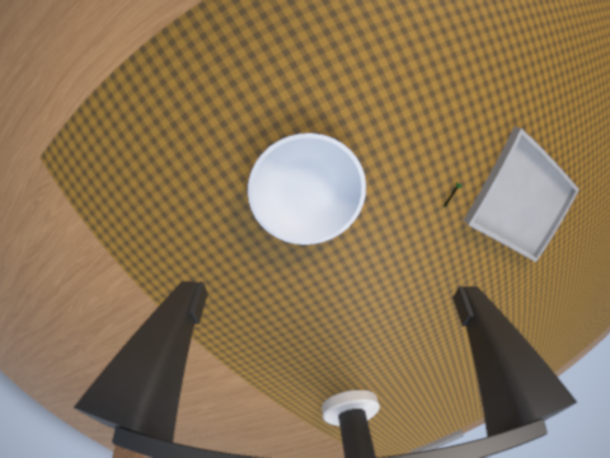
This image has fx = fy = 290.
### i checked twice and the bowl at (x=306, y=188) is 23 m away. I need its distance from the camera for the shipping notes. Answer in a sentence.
It looks closer to 23.4 centimetres, so I'd double-check that 23 m.

